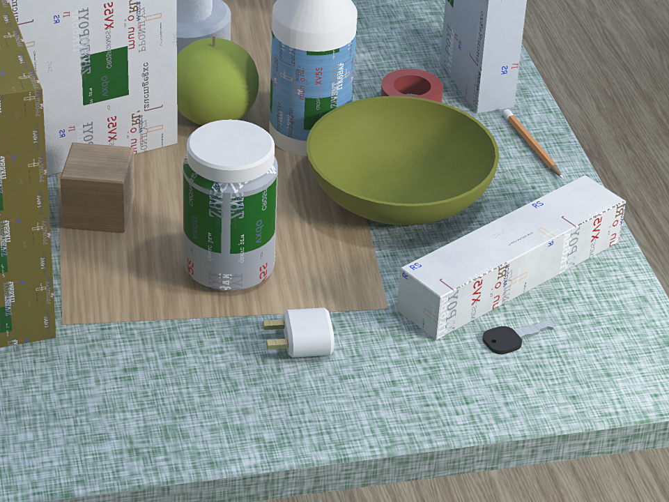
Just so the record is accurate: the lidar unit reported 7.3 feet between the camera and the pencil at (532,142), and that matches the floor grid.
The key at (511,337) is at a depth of 6.4 feet.
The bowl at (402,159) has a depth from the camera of 7.2 feet.
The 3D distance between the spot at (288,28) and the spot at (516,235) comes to 1.1 feet.
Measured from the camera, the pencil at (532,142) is 7.3 feet away.
